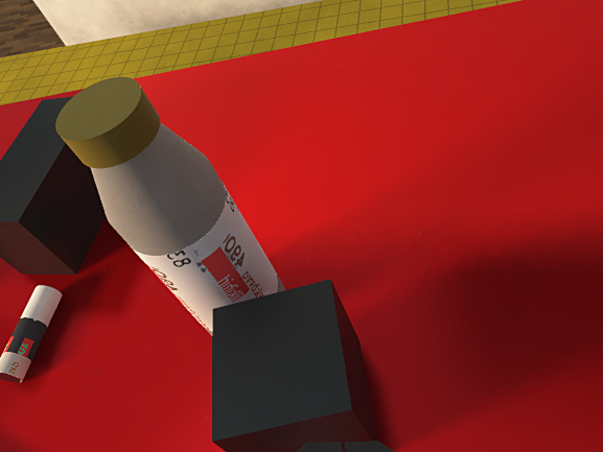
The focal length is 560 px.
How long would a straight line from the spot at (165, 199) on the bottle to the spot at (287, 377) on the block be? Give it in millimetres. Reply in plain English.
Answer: Approximately 74 mm.
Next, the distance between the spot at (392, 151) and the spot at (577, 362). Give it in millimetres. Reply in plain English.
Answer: Roughly 150 mm.
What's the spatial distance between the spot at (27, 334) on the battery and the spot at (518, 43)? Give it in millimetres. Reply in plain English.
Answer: Roughly 332 mm in a straight line.
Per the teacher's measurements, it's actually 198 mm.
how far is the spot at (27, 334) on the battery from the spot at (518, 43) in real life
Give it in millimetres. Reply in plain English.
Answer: No need to estimate: it's 198 mm.
